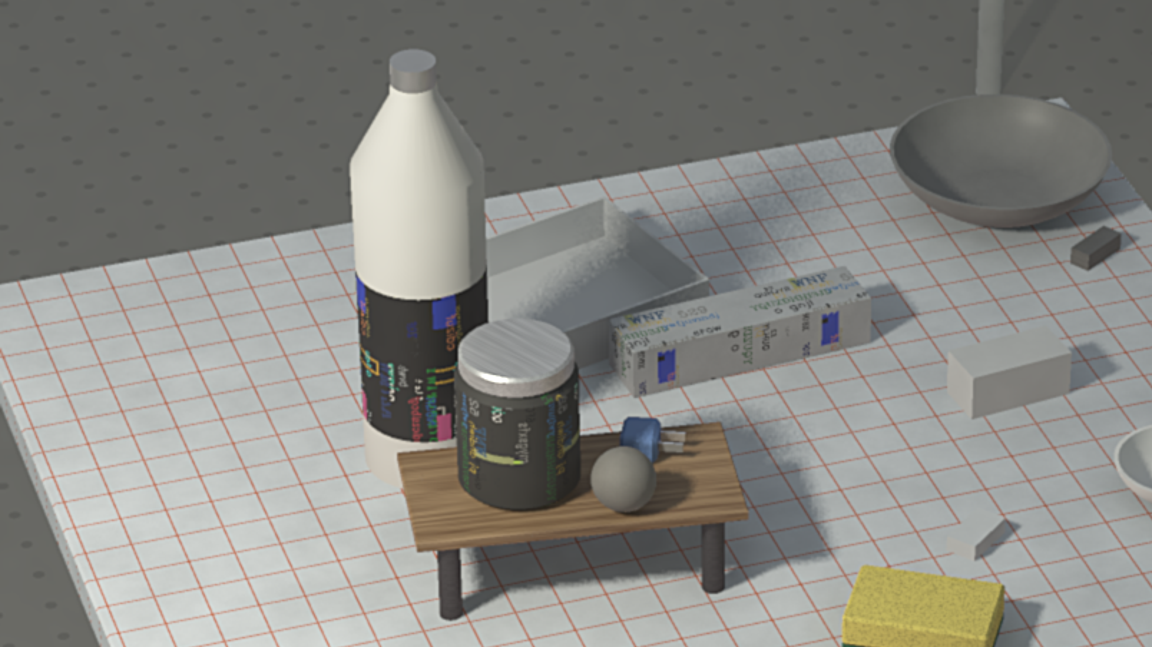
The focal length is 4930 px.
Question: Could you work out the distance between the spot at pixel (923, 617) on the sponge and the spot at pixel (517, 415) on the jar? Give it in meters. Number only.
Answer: 0.29

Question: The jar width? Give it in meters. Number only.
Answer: 0.08

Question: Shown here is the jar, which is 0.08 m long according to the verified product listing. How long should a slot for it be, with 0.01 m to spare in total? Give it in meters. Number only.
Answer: 0.09

